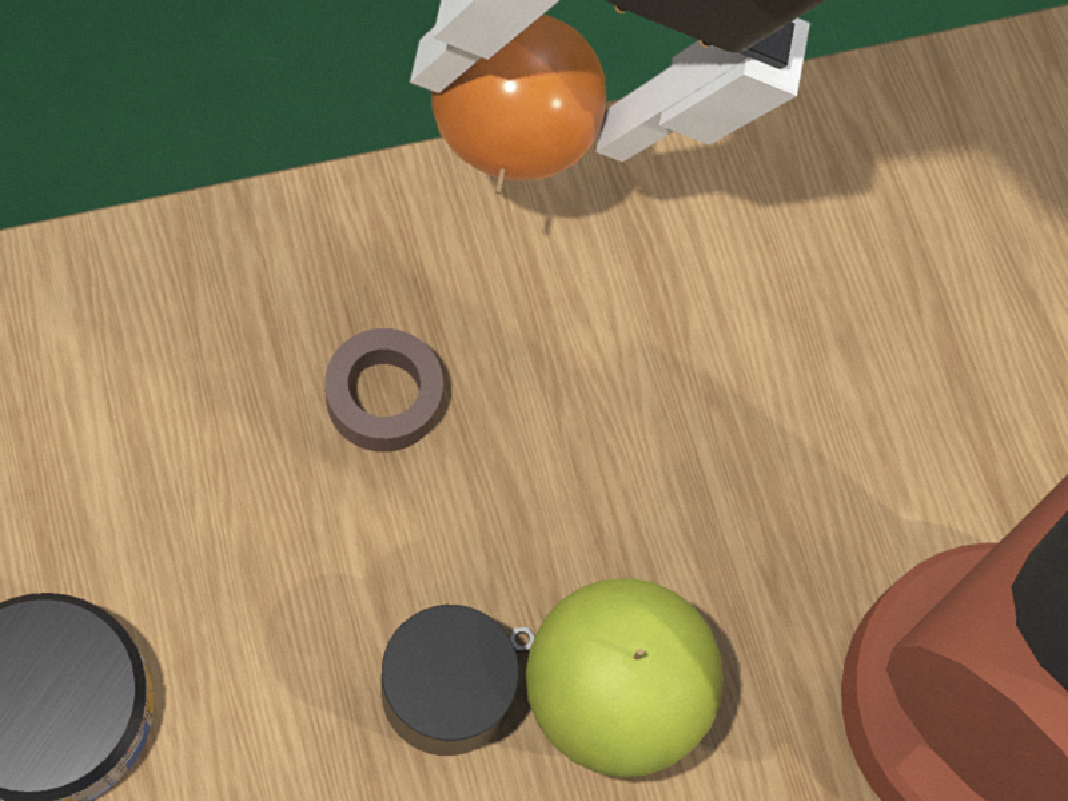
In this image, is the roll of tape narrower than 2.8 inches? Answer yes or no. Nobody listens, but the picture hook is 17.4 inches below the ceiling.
Yes.
